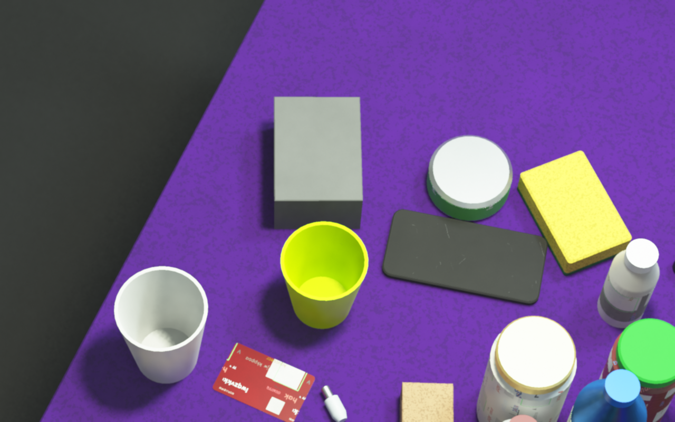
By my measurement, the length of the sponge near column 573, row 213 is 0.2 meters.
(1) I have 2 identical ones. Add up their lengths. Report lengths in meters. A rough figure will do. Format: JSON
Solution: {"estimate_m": 0.4}
